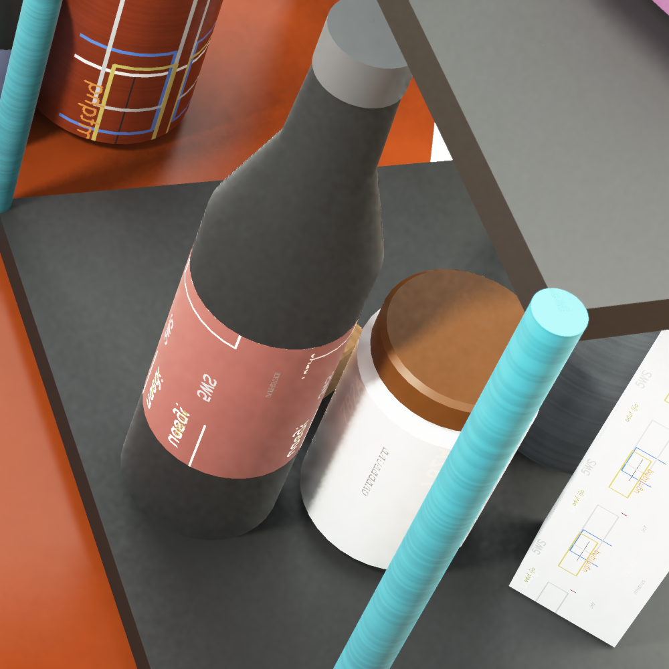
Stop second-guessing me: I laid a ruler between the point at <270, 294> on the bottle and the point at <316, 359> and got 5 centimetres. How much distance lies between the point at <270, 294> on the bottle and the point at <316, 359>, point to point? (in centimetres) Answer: 5 centimetres.
